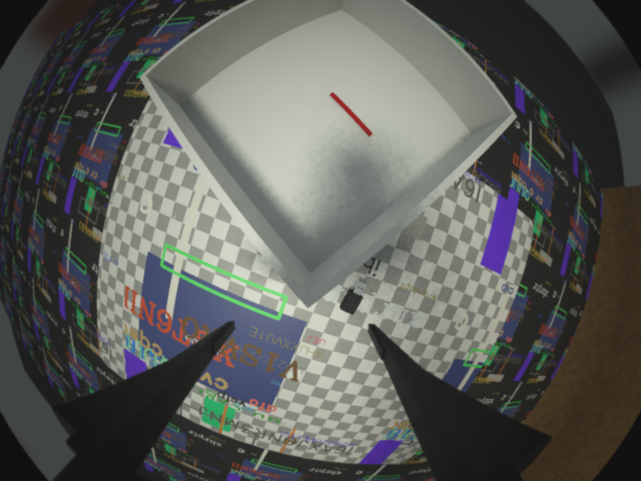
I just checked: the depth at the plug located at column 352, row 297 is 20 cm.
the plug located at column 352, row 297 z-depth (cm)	20
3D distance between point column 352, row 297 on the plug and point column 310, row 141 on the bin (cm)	15
